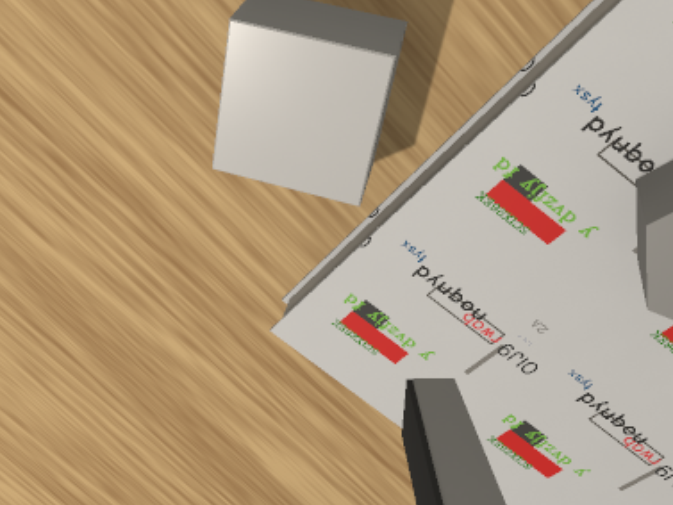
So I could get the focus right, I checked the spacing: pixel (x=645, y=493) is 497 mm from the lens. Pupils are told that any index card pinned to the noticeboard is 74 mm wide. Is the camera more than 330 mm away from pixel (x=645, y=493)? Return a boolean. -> true
